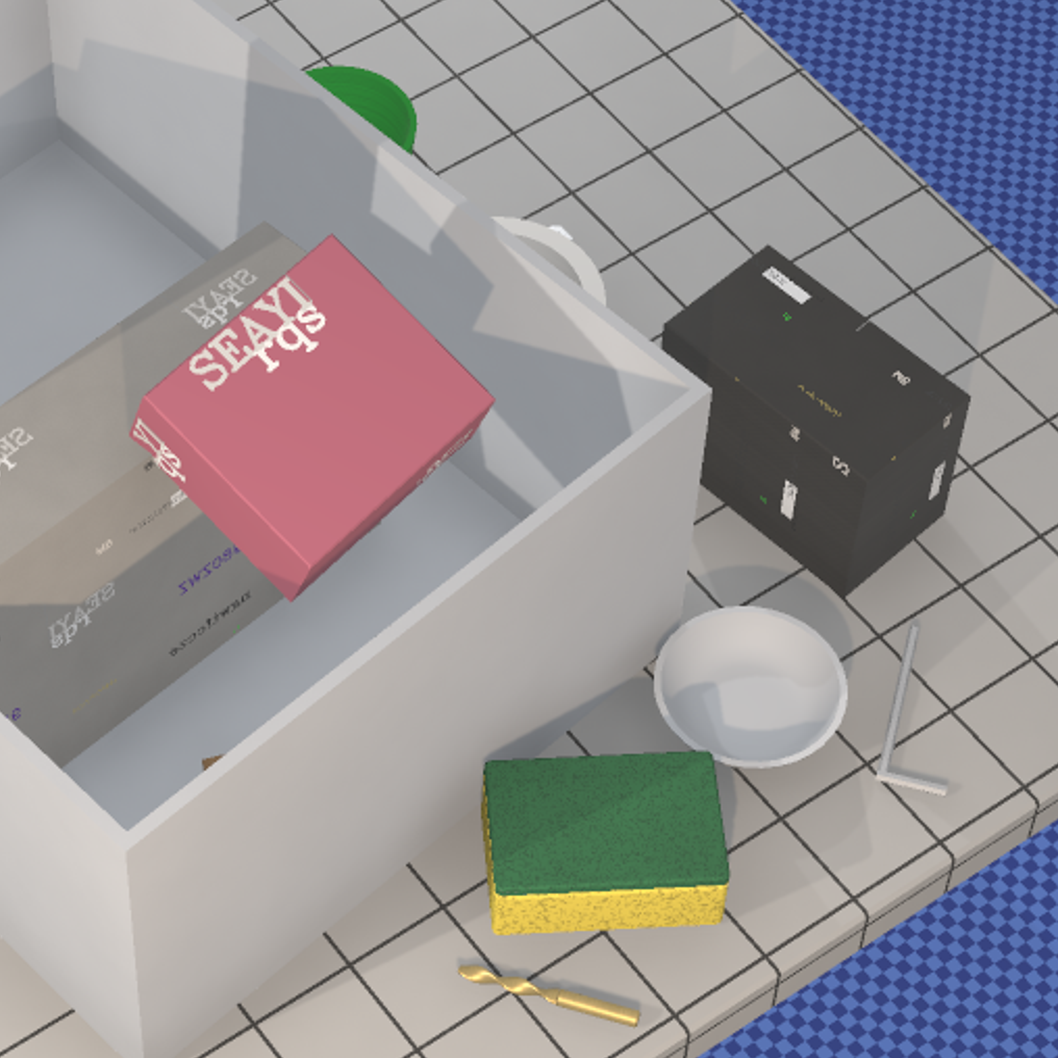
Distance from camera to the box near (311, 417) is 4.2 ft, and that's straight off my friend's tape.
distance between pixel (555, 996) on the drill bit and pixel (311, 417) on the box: 0.8 ft
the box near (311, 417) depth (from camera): 4.2 ft
